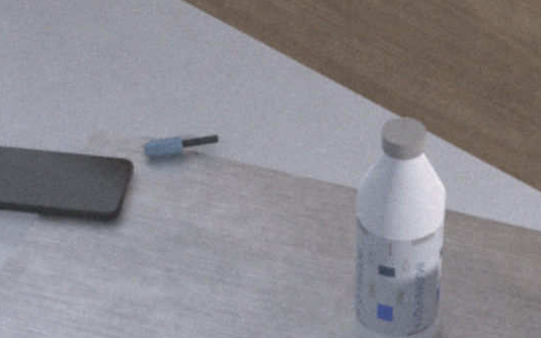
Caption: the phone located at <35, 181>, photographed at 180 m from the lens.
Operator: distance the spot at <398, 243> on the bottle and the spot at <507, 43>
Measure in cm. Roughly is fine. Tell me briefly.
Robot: Just about 49 cm.
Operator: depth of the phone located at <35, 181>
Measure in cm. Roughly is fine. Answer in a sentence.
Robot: It looks closer to 182 cm, so I'd double-check that 180 m.
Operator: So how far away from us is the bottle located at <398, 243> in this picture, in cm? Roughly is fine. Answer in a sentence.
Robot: I'd say 162 cm.
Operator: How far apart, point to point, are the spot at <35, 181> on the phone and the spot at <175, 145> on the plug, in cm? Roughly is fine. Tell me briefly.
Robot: Around 11 cm.
